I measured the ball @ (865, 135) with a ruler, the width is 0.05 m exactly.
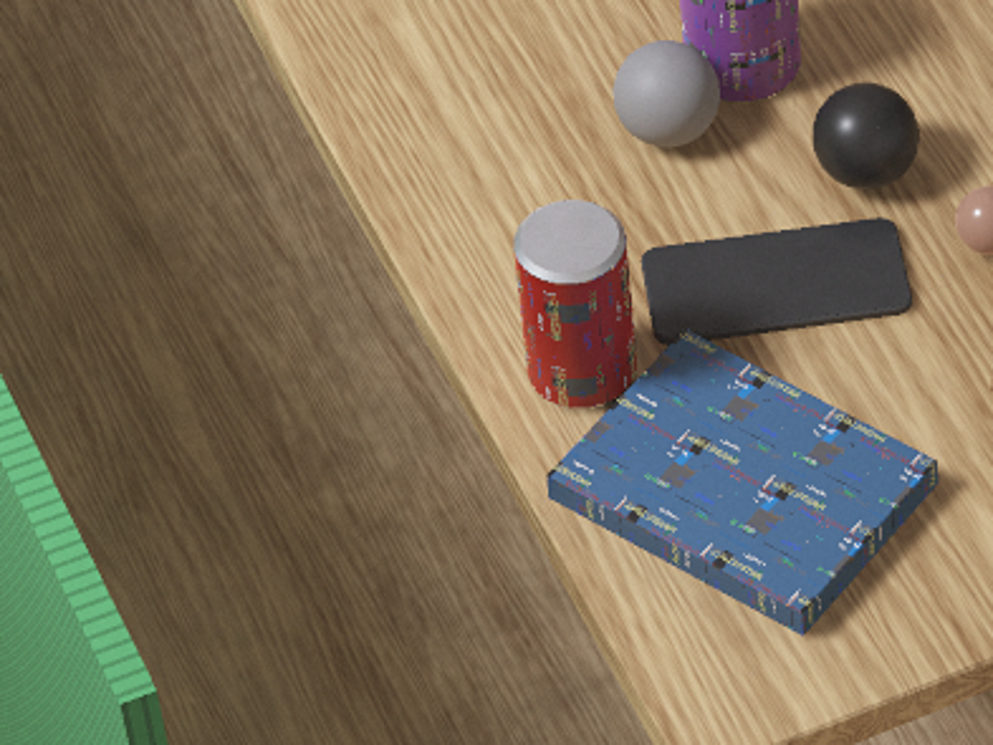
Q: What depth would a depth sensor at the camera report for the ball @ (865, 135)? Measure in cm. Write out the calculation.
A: Actual span ≈ 5.0 cm (as stated)
Opposite edges: (812, 136), (918, 136)
Span in pixels = 918 − 812 = 106 px
Focal length ≈ 5330 px
Distance = focal length × actual span / span in pixels = 5330 × 5.0 / 106 = 251.4 cm
